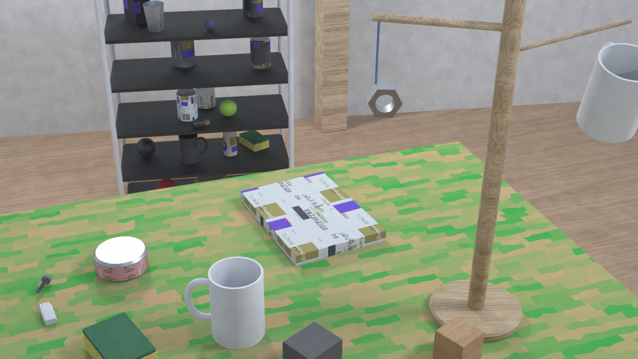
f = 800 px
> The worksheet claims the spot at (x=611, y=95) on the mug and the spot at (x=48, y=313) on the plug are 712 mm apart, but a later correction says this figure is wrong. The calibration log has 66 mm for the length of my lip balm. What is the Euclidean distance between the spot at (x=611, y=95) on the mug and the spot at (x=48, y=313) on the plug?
835 mm
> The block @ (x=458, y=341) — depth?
1078 mm
